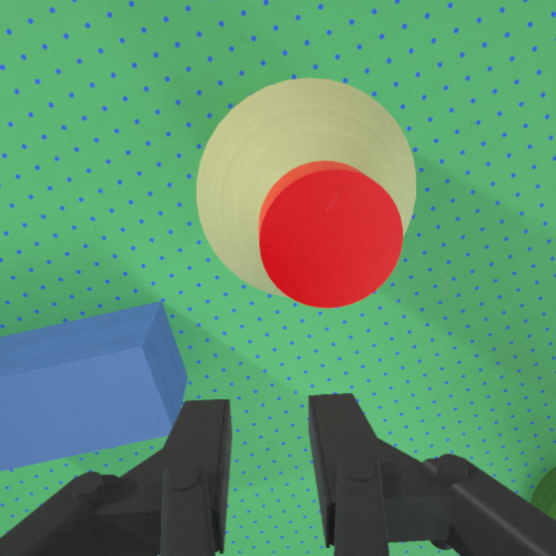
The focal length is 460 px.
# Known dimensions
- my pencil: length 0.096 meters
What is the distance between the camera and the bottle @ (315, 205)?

0.092 meters

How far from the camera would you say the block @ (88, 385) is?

0.217 meters

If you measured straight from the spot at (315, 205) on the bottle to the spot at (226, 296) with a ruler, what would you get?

0.172 meters

